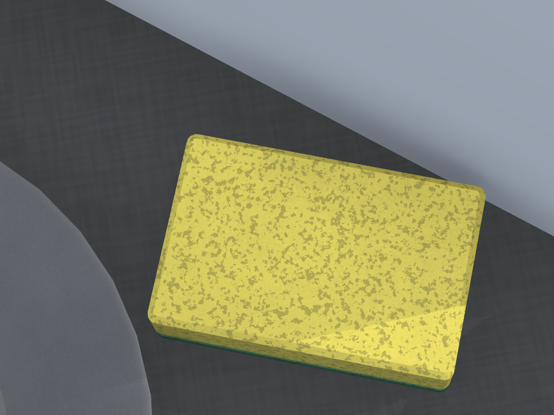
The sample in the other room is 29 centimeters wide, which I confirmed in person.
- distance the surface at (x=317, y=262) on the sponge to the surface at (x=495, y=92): 9 centimeters
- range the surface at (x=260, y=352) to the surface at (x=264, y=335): 1.8 centimeters
